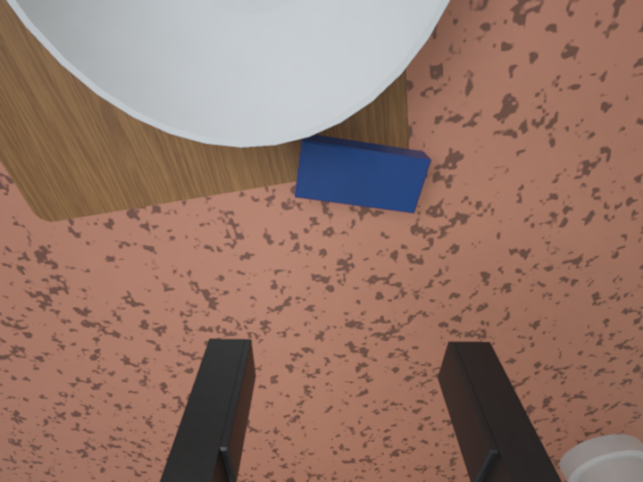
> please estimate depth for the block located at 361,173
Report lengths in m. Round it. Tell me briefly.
Maybe 0.21 metres.
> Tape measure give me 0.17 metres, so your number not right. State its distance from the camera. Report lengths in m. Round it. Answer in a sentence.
The answer is 0.17 metres.
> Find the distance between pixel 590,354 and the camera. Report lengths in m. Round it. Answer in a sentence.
It's 0.26 metres away.
